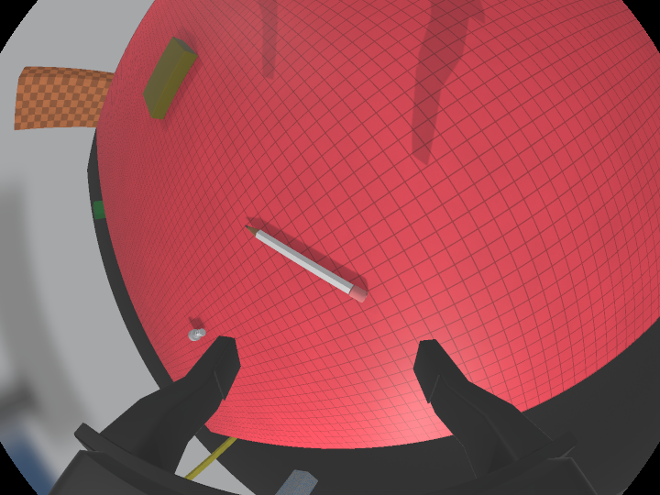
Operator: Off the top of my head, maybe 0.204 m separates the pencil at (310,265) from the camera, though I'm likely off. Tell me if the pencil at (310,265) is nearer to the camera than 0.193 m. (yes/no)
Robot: Yes
